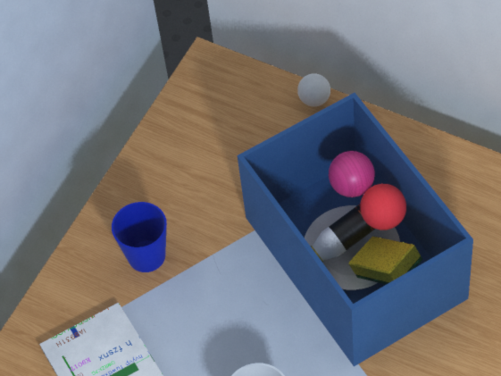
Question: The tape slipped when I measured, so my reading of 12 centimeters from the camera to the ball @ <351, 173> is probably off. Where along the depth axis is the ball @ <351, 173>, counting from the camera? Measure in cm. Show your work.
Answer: Real span ≈ 6.4 cm
Edge pixels: (335, 158), (367, 189)
Span in pixels = sqrt((367 - 335)^2 + (189 - 158)^2) = 45 px
Focal length ≈ 1640 px
Depth = focal length * real span / span in pixels = 1640 * 6.4 / 45 = 233.2 cm
